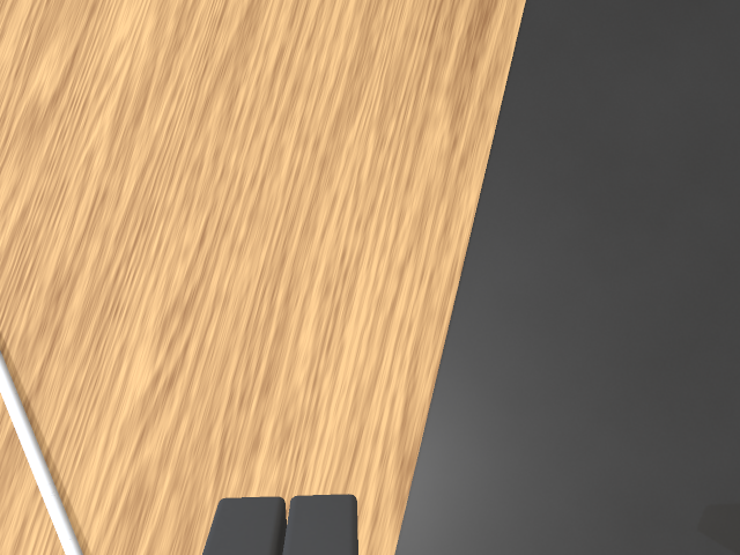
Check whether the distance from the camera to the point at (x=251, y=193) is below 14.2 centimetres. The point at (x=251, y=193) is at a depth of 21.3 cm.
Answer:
No
